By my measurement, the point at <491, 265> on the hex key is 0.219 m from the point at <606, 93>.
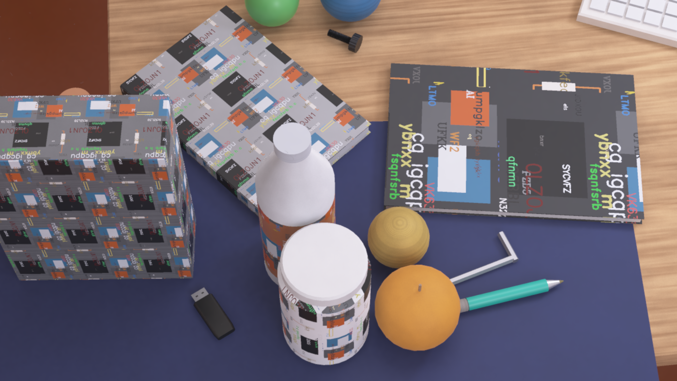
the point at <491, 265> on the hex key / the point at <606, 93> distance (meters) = 0.219
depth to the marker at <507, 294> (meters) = 1.056
